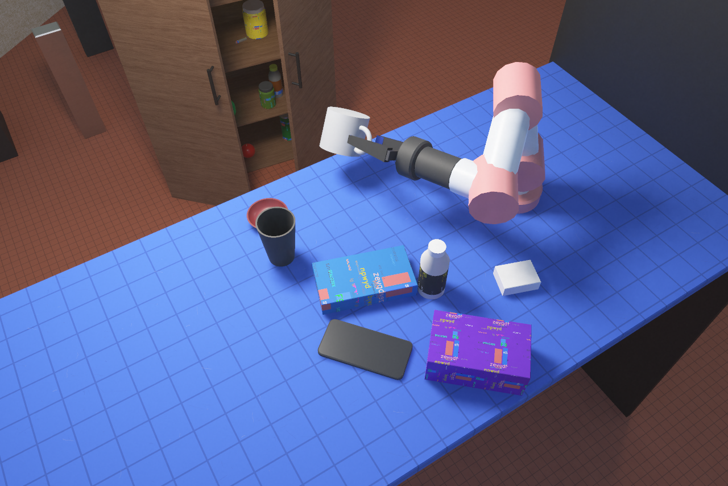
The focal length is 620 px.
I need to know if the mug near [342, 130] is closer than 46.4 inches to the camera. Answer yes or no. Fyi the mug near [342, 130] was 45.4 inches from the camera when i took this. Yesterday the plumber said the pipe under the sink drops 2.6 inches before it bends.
yes
